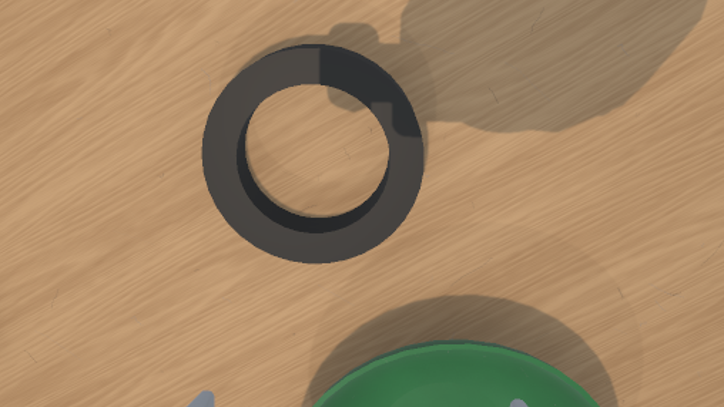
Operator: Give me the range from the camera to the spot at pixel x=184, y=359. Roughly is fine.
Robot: 39 centimeters
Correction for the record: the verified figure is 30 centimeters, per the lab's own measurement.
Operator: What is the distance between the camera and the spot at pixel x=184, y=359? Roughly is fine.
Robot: 30 centimeters
